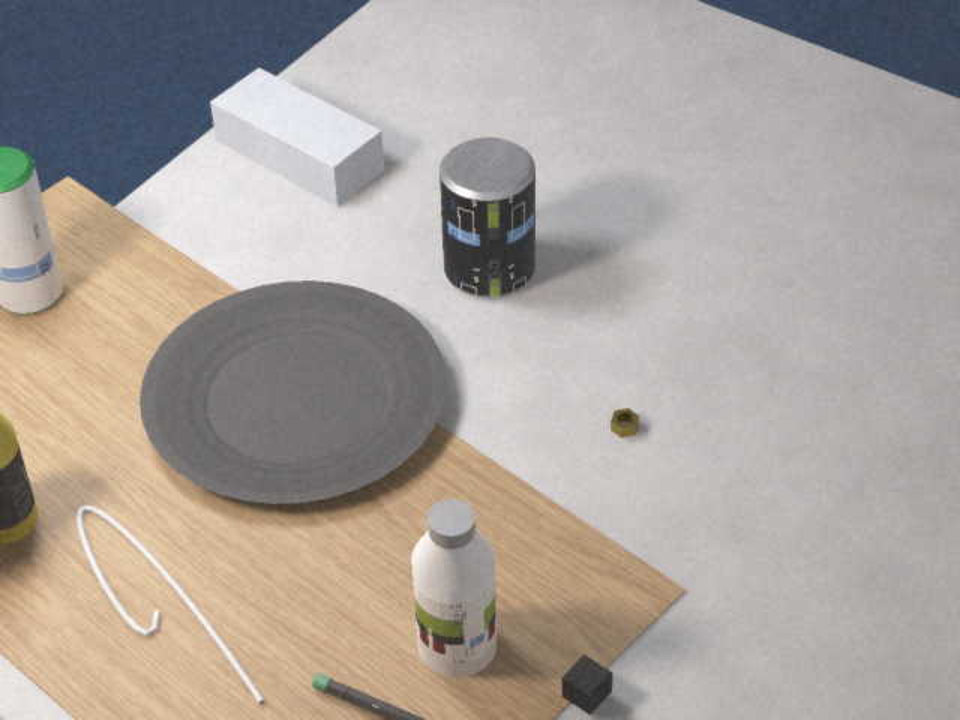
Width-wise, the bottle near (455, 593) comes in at 0.05 meters.
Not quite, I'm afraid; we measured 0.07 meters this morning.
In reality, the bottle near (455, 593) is 0.07 meters wide.
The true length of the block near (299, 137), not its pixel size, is 0.21 meters.
